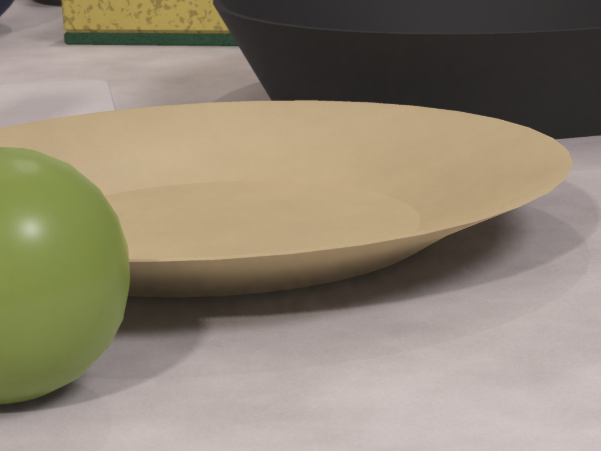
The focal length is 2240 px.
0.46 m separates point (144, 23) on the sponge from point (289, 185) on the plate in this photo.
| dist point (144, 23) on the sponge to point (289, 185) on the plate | 0.46 m |
